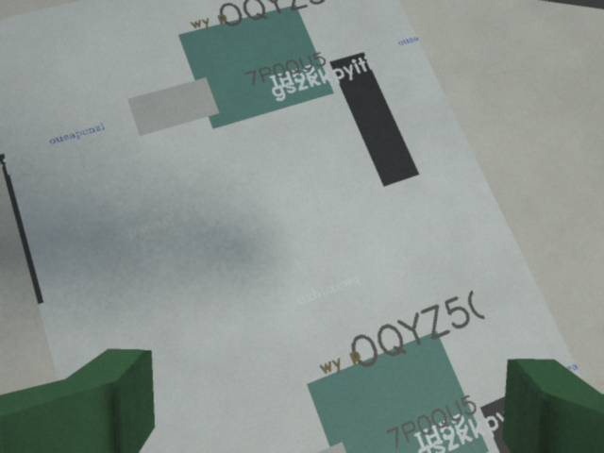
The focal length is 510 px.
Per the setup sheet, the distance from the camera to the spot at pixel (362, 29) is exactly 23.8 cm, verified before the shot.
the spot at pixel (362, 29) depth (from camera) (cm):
23.8
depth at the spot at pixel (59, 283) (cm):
19.4
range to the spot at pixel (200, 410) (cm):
18.7
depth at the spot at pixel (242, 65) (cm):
22.6
